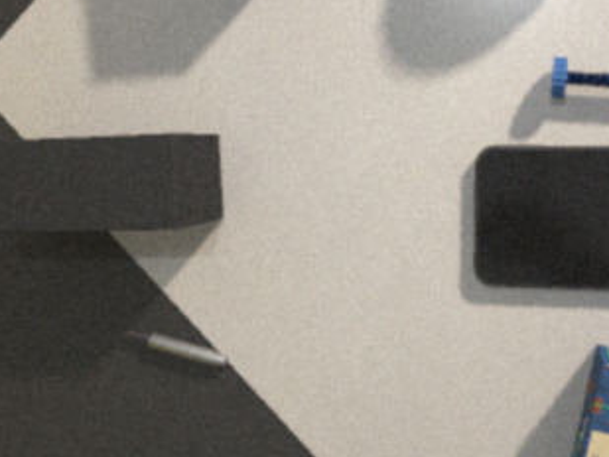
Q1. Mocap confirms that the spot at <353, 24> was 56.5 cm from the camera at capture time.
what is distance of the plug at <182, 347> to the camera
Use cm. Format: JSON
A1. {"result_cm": 61.5}

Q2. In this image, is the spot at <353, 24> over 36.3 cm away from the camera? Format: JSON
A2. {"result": true}

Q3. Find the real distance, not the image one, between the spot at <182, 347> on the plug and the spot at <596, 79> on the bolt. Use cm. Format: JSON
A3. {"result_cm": 34.9}

